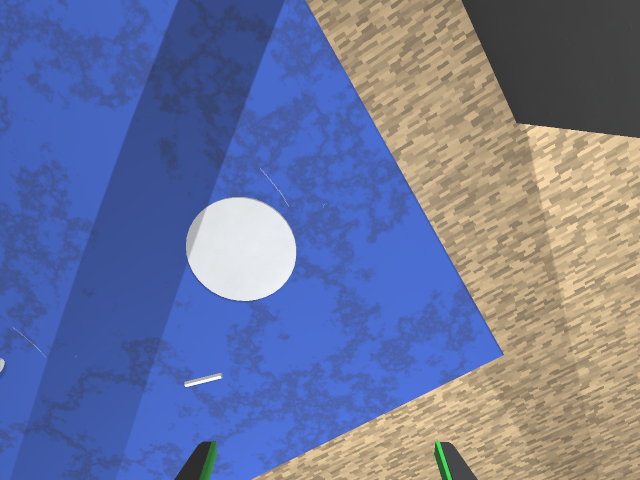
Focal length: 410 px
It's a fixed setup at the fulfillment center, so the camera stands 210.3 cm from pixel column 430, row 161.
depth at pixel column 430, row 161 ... 210.3 cm.
